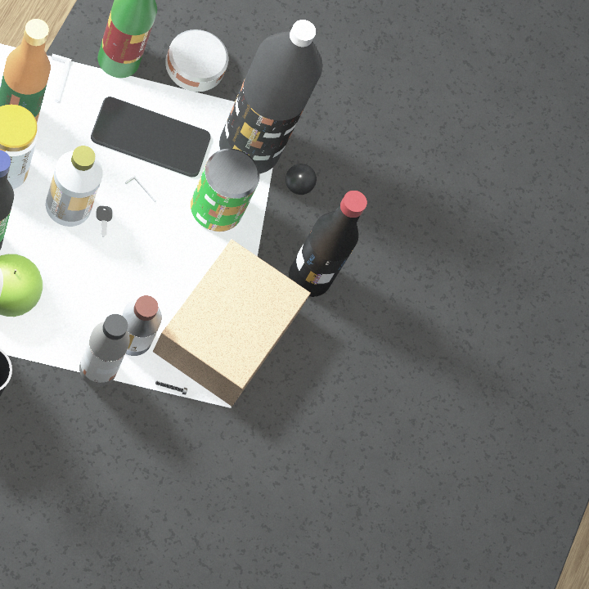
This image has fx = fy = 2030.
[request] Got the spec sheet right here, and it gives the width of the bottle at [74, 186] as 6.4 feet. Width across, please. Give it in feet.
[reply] About 0.2 feet, going by the photo. Is 6.4 feet a typo?
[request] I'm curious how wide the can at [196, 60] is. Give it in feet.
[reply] 0.3 feet.
